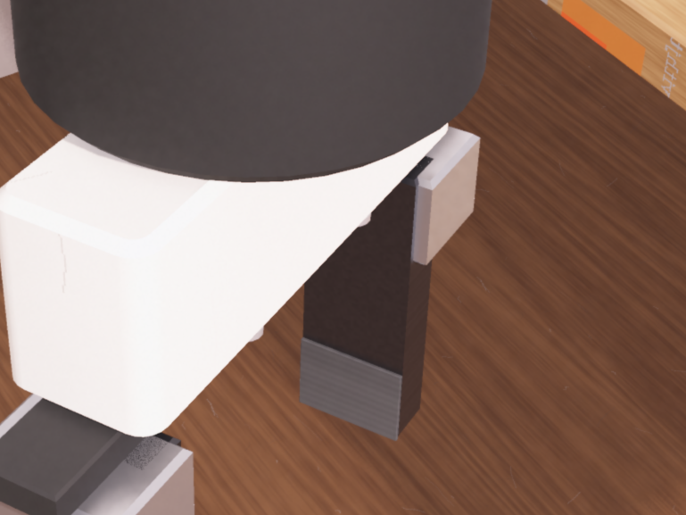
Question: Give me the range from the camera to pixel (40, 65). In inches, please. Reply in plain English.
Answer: It's roughly 9.1 inches from the lens.

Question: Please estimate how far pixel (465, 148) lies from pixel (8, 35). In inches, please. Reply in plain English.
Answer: Somewhere around 68.9 inches.

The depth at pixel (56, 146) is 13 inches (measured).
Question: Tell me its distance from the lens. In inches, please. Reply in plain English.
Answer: It's 13 inches away.

